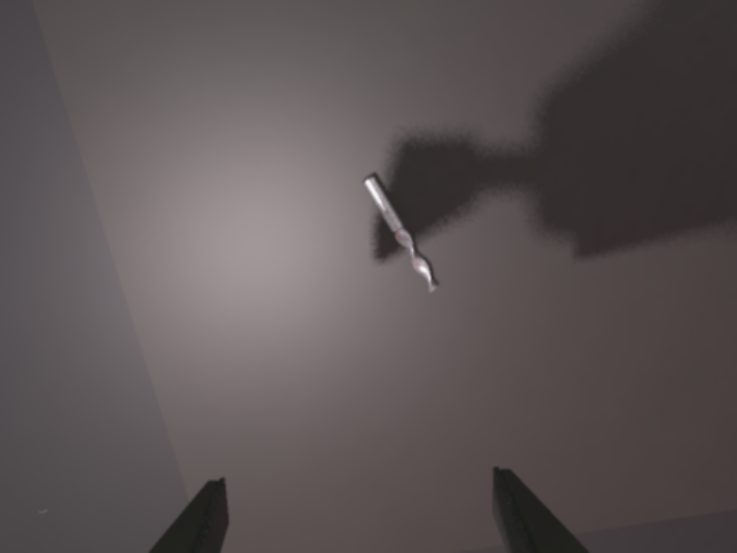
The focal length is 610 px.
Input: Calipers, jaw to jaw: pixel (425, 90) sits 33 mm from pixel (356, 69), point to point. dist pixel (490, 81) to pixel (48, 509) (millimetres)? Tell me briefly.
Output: Straight line: 332 mm.
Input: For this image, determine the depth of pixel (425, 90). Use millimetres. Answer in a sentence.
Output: The camera is 280 mm from pixel (425, 90).
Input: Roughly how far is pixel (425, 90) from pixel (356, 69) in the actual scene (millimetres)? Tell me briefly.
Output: 33 mm
